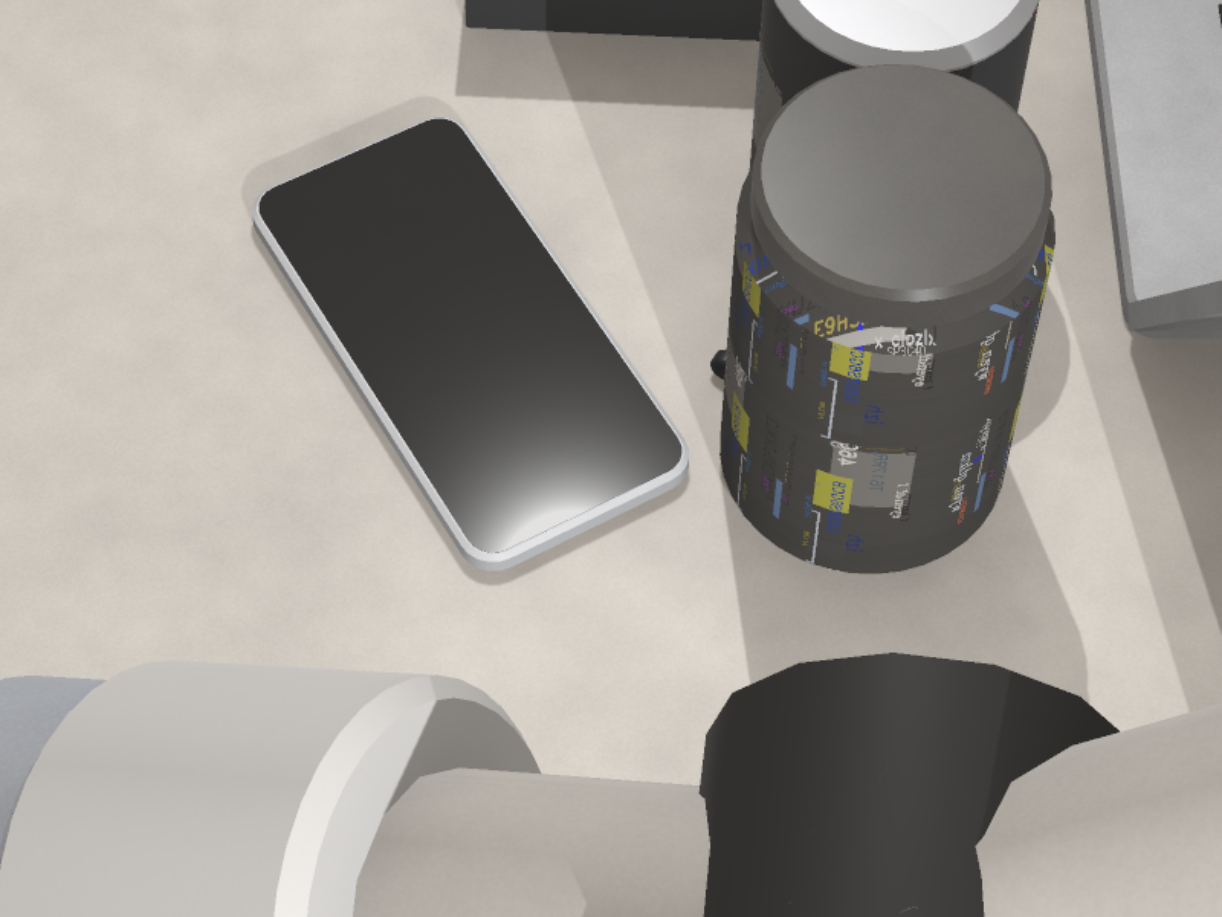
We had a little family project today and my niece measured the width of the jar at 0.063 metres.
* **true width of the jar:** 0.063 metres
